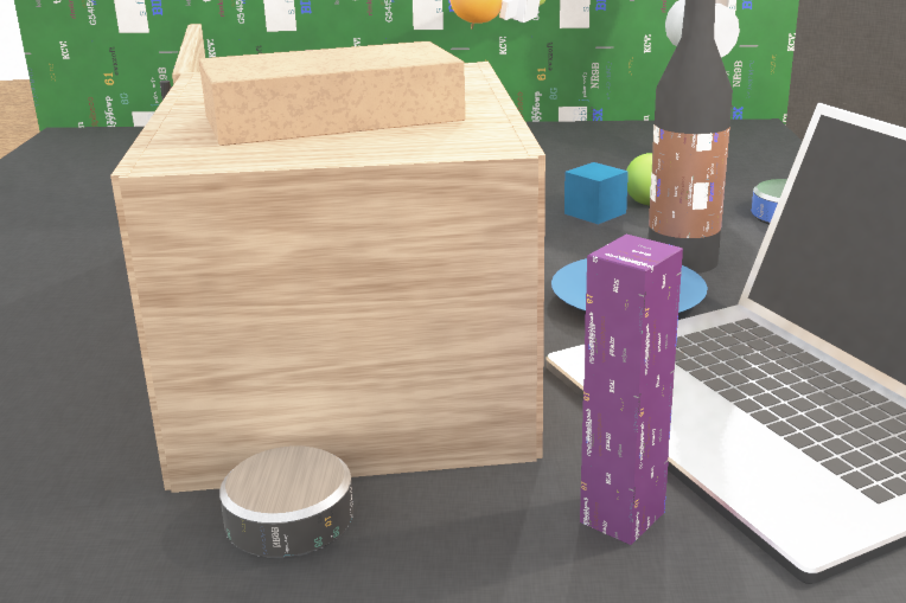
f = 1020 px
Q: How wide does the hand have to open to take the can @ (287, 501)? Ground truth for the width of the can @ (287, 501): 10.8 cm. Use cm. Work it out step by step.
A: Real size ≈ 10.8 cm (from the question)
So the width is 10.8 cm.
